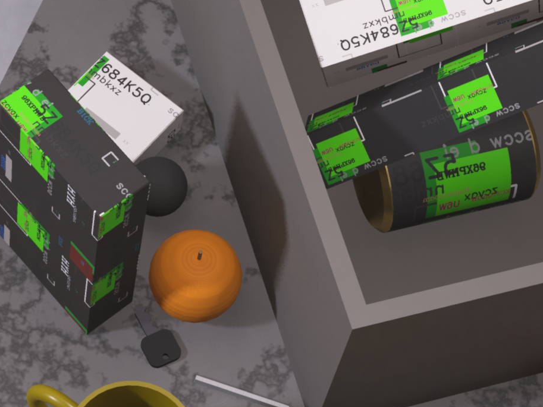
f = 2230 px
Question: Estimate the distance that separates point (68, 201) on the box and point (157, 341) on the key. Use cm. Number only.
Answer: 17

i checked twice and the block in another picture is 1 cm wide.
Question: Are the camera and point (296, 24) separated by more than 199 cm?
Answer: nope

